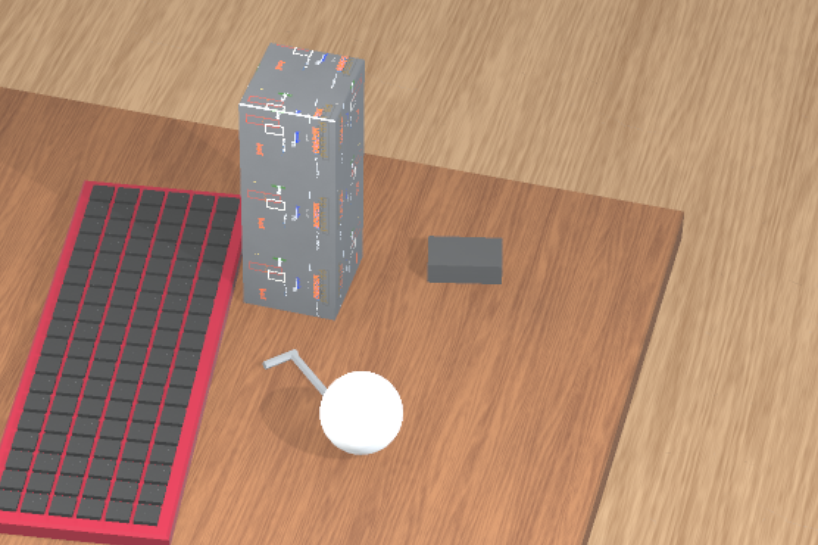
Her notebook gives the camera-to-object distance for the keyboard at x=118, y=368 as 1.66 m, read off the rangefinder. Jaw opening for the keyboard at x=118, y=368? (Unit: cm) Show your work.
Depth ≈ 166.0 cm (as stated)
Opposite edges: (33, 344), (209, 388)
Size in pixels = √((209 - 33)² + (388 - 344)²) = 181 px
Focal length ≈ 2970 px
True size = depth × size in pixels / focal length = 166.0 × 181 / 2970 = 10.1 cm
